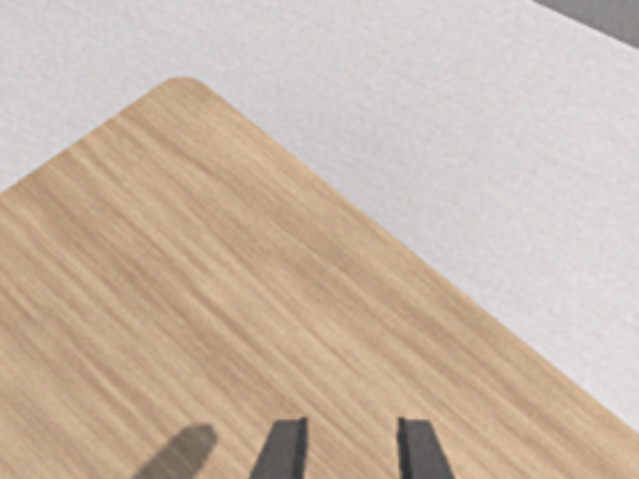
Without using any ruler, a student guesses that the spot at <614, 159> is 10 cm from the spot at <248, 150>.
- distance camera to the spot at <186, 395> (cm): 24.4
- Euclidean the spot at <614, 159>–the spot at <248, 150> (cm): 13.1
